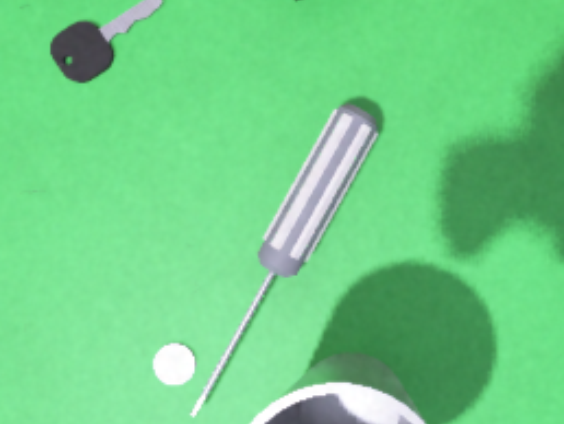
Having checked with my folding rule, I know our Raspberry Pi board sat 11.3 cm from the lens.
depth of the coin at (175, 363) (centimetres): 32.9
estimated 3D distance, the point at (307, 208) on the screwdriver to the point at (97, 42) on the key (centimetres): 11.8
